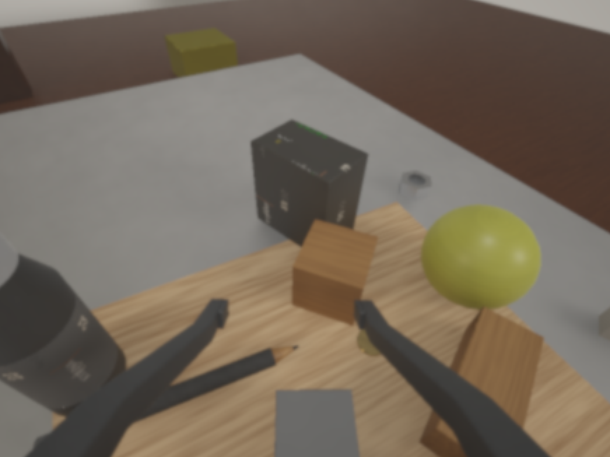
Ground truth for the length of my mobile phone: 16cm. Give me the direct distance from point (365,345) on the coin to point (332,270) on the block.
5.3cm.
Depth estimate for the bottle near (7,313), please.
11.8cm.
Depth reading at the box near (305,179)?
21.2cm.
